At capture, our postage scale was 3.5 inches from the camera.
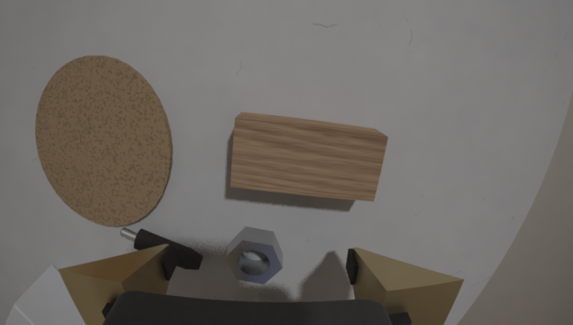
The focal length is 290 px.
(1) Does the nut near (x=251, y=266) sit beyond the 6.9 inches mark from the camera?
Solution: Nope.
